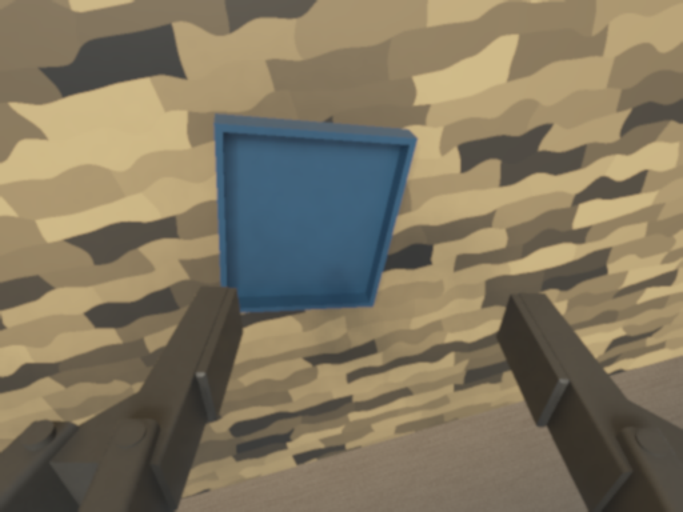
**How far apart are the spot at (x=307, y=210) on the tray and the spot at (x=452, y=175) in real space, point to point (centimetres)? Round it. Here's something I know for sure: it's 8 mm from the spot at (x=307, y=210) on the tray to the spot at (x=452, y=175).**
I think there's been a mix-up: it looks like 8 centimeters, not 8 mm.

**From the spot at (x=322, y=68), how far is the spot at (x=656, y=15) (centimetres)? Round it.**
around 15 centimeters

